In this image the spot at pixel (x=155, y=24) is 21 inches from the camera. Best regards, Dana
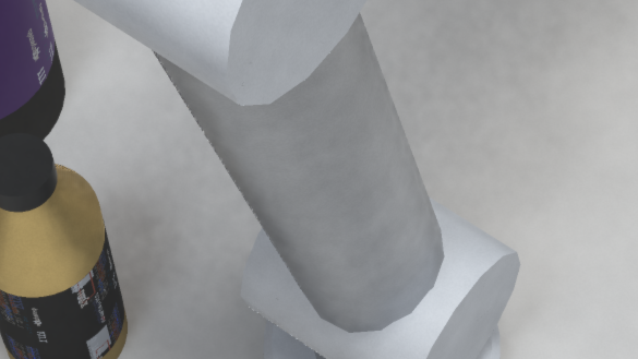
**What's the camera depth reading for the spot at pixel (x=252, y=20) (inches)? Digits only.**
20.6

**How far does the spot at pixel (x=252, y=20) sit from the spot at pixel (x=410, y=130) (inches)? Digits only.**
20.3

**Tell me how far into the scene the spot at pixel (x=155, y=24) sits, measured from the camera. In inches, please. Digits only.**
21

